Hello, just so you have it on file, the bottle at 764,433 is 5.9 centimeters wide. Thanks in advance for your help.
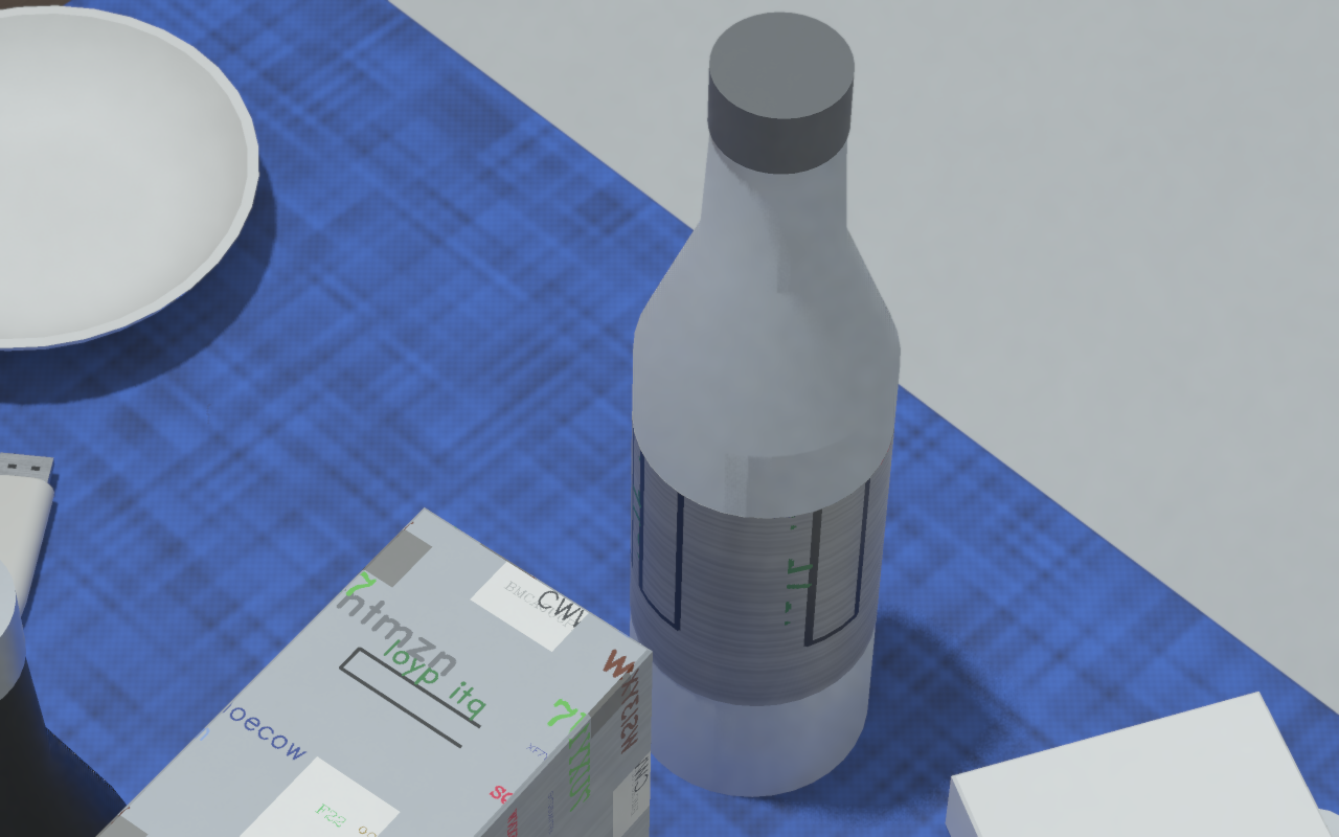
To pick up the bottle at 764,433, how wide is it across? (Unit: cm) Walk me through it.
True span ≈ 5.9 cm (from the question)
Answer: 5.9 cm
